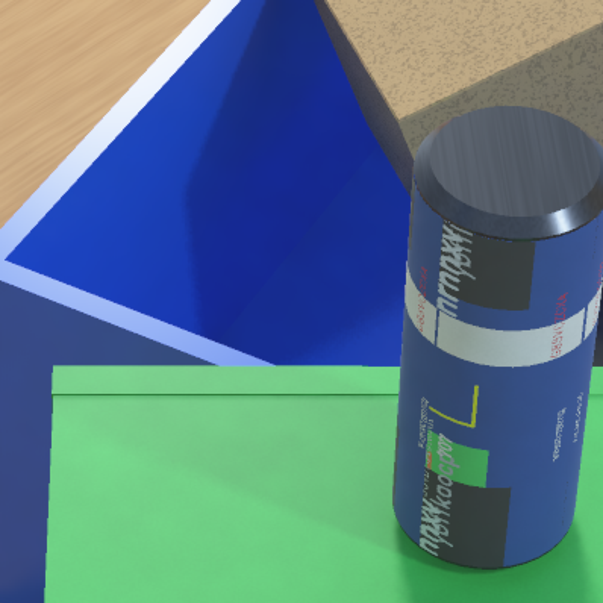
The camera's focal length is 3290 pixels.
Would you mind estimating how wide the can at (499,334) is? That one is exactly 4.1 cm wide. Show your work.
Actual size = 4.1 cm (from the question)
So the width is 4.1 cm.
